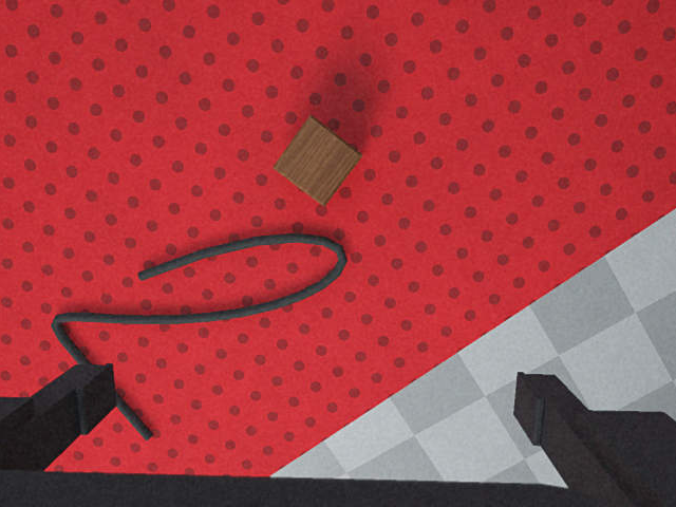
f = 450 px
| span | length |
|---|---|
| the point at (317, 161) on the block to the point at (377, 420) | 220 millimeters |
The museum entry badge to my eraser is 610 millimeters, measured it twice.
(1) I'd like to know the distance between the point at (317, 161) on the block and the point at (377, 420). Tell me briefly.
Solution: From what you told me, 220 millimeters.
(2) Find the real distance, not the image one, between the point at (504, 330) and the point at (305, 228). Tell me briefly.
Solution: Straight line: 177 millimeters.
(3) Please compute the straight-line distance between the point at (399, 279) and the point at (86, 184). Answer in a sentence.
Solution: It comes to 252 millimeters.
